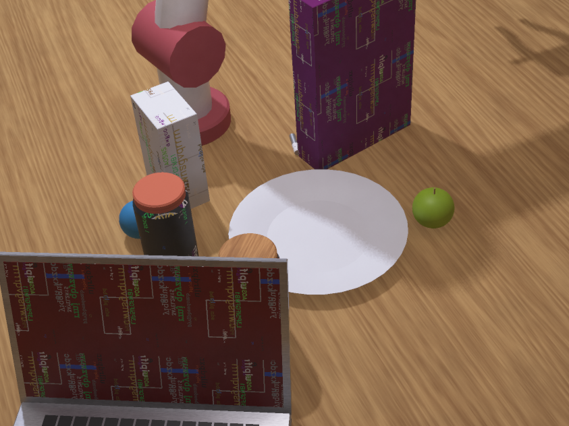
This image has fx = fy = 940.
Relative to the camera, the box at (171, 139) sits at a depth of 1314 millimetres.
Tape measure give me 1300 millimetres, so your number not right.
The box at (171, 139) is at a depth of 1300 millimetres.
